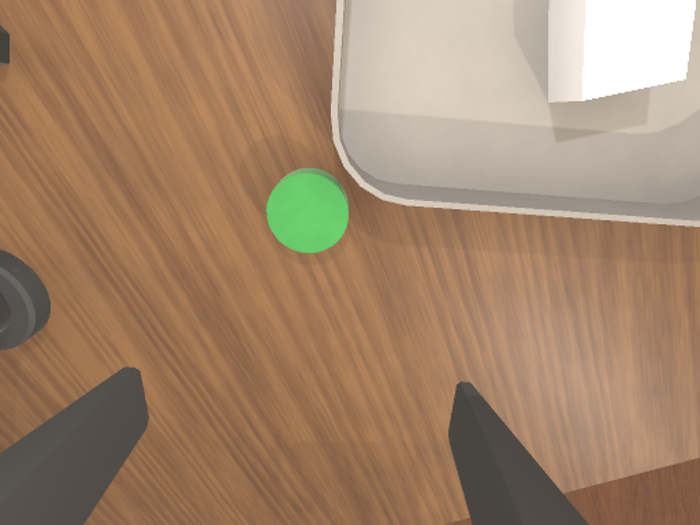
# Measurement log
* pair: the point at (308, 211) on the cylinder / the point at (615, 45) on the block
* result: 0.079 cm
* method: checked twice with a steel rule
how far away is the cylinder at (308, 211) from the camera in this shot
26.4 cm
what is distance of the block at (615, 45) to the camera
21.1 cm
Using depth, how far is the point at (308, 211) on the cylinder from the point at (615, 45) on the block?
It looks closer to 20.9 cm, so I'd double-check that 0.079 cm.
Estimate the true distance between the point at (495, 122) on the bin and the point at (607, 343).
23.4 cm
